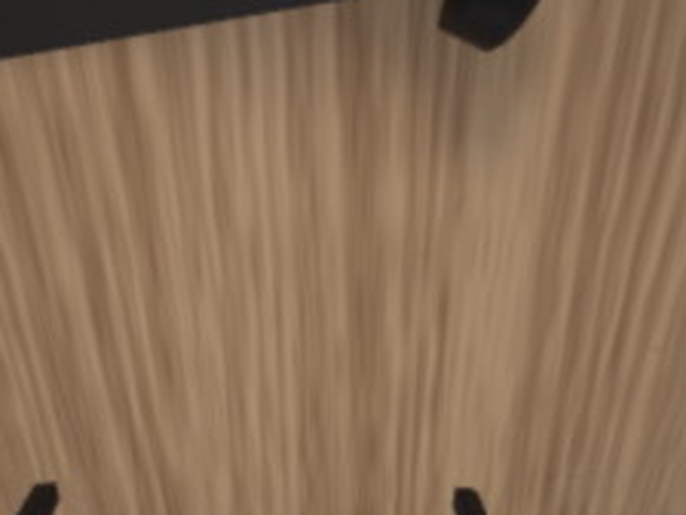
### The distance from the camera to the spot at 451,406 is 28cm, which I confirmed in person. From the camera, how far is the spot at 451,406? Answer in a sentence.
That's given as 28cm.

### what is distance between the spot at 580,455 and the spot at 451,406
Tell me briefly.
Straight line: 6.8cm.

